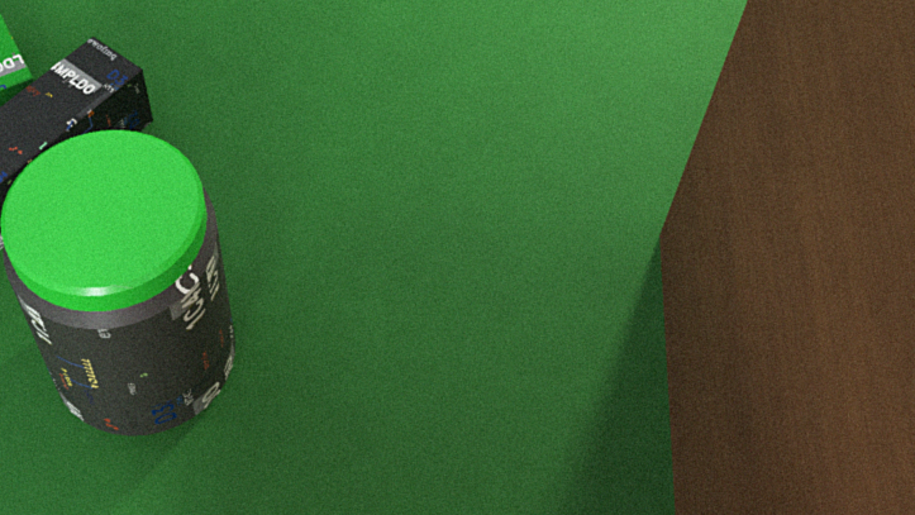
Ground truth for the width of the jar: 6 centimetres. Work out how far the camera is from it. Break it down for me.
Physical size ≈ 6.0 cm (from the question)
Endpoints: (18, 300), (222, 266)
Size in pixels = sqrt((222 - 18)^2 + (300 - 266)^2) = 207 px
Focal length ≈ 1160 px
Distance = focal length * physical size / size in pixels = 1160 * 6.0 / 207 = 33.6 cm
